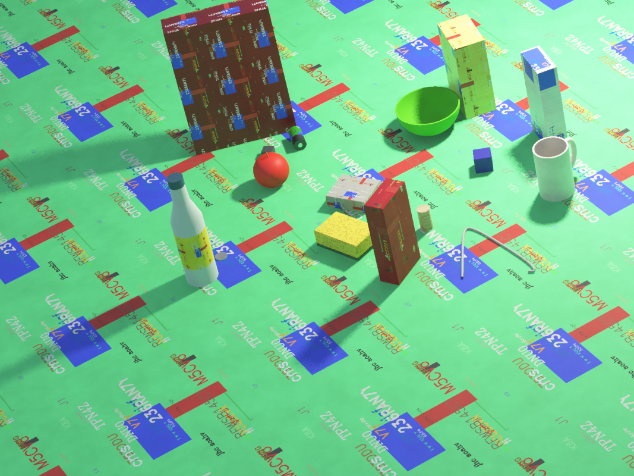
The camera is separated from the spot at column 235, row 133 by 4.7 m.
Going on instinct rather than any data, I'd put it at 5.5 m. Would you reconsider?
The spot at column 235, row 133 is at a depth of 4.7 m.
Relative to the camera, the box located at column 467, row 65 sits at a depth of 4.6 m.
